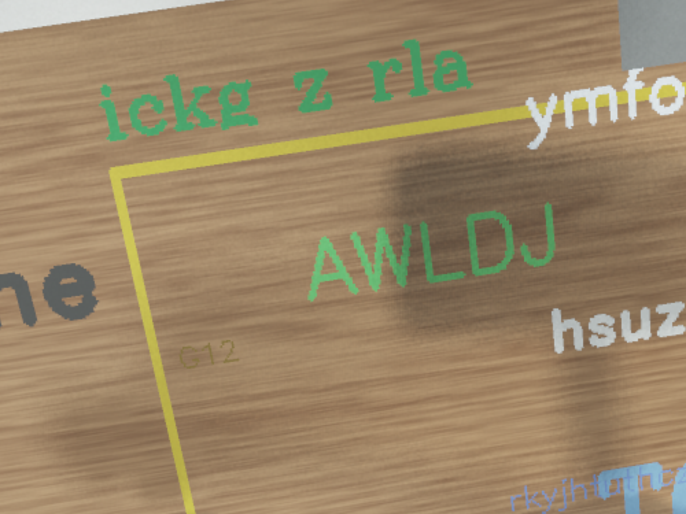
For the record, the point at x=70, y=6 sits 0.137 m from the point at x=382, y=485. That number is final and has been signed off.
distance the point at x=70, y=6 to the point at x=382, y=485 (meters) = 0.137
